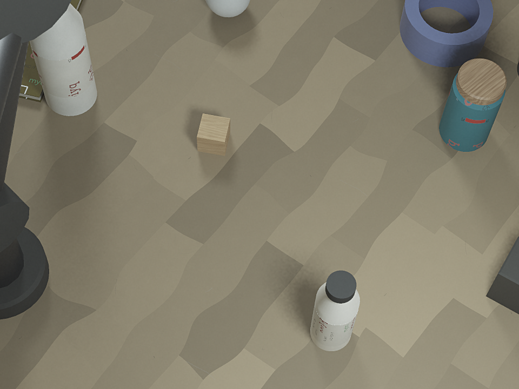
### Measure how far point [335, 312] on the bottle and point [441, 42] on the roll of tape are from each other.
It's about 15.7 in.

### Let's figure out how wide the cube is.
It's about 1.4 in across.

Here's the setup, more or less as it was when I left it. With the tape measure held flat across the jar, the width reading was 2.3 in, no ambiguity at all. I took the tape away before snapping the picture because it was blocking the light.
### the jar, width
Based on your figure, 2.3 in.

